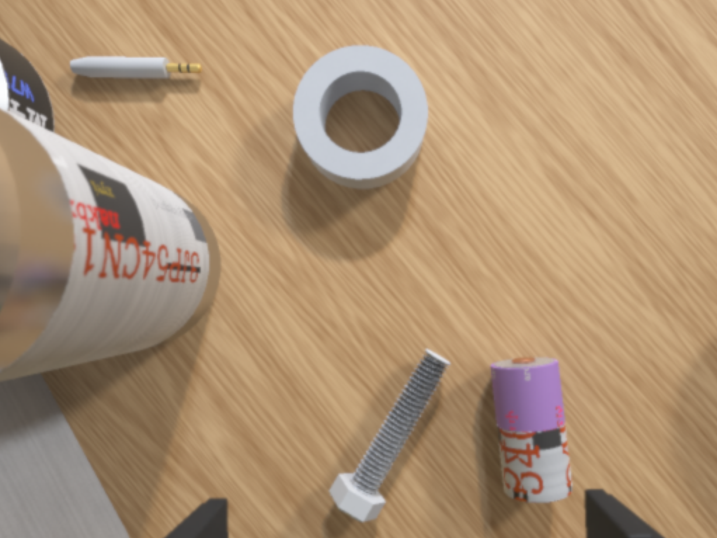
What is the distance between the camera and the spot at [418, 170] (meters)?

around 0.221 metres

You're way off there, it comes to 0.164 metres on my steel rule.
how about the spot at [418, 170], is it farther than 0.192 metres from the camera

no

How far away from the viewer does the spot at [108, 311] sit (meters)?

around 0.106 metres

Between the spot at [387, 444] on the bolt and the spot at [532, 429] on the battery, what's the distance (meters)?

around 0.041 metres

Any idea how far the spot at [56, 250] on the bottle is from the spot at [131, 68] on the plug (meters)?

around 0.101 metres

